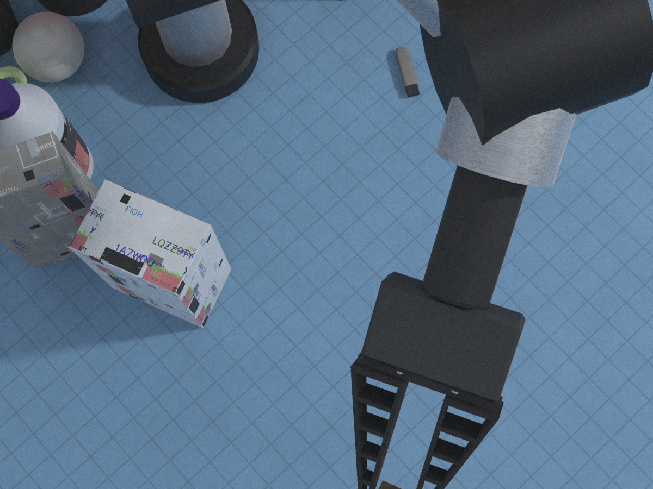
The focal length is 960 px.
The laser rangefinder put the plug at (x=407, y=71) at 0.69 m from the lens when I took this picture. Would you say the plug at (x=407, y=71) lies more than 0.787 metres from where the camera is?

Nope.

